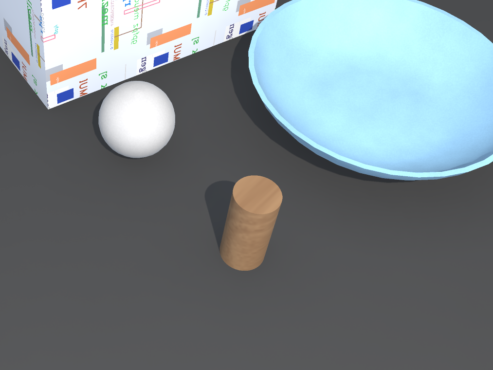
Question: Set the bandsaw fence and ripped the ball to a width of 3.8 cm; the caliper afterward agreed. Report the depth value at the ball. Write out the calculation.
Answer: Actual span = 3.8 cm (from the question)
Edges: (99, 119), (174, 119)
Span in the image = 174 - 99 = 75 px
Focal length: about 730 px
Distance from the camera = focal length * actual span / span in the image = 730 * 3.8 / 75 = 37.0 cm
